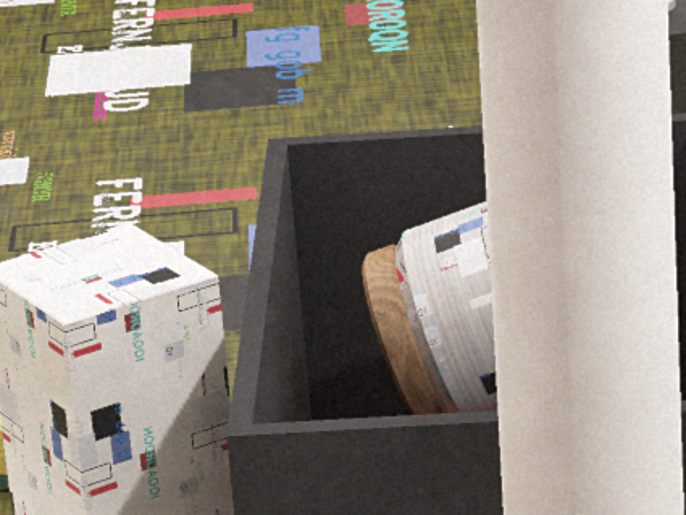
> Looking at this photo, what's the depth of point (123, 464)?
1.31 m
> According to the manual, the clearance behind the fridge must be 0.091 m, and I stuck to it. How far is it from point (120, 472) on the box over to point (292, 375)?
0.14 m
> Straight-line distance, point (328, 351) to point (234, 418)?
0.3 m
